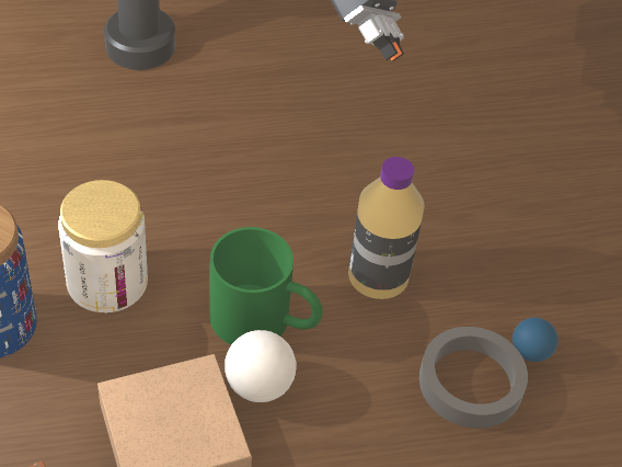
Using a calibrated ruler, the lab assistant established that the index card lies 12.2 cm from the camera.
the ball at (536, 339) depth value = 116.2 cm
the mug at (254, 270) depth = 120.3 cm
